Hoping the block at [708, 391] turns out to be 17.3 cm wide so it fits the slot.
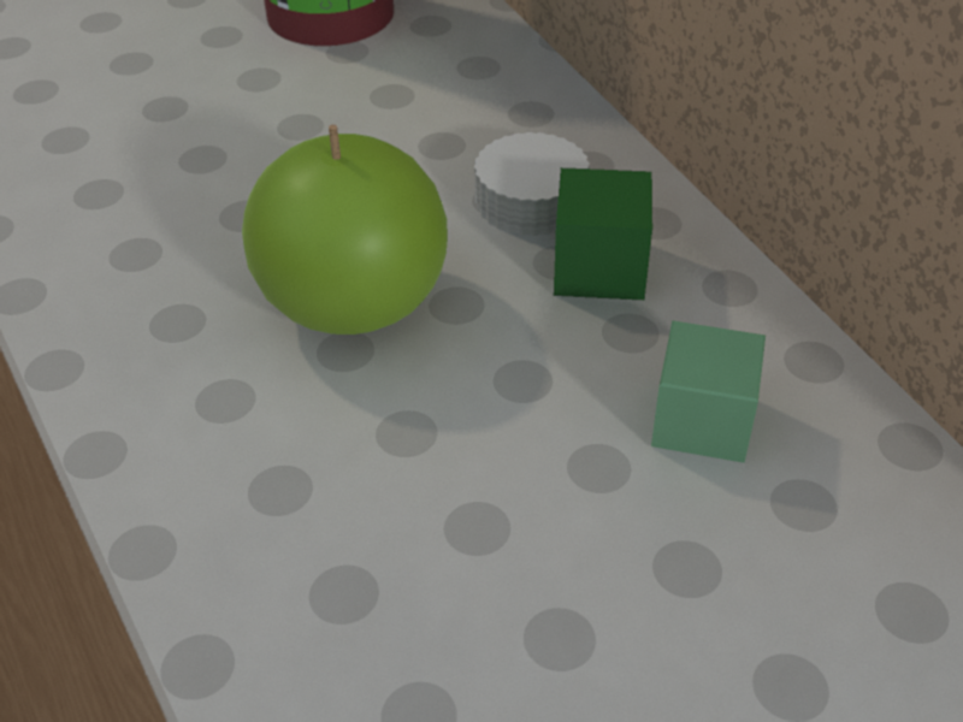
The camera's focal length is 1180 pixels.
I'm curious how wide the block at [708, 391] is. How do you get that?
Distance ~ 31.1 cm
Opposite edges: (659, 383), (758, 399)
Span in pixels = sqrt((758 - 659)**2 + (399 - 383)**2) = 100 px
Real span = distance * span in pixels / focal length = 31.1 * 100 / 1180 = 2.6 cm
